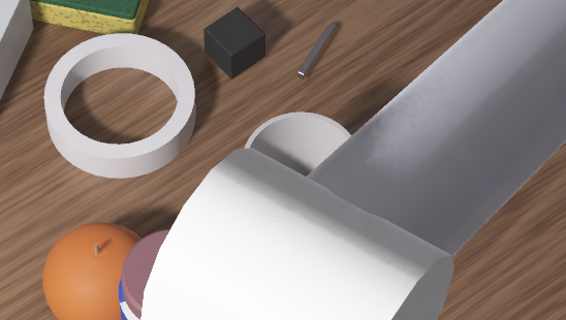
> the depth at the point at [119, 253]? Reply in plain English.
Measured from the camera, the point at [119, 253] is 1.322 meters away.
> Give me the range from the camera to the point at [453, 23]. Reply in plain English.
The point at [453, 23] is at a depth of 1.491 meters.
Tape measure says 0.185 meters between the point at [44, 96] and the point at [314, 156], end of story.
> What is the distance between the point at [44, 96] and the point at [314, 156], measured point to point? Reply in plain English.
Straight-line distance, the point at [44, 96] to the point at [314, 156]: 0.185 meters.
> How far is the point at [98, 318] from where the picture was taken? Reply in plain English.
The depth of the point at [98, 318] is 1.32 meters.
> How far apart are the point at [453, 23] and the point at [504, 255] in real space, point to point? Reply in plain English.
Going straight from the point at [453, 23] to the point at [504, 255] covers 0.181 meters.
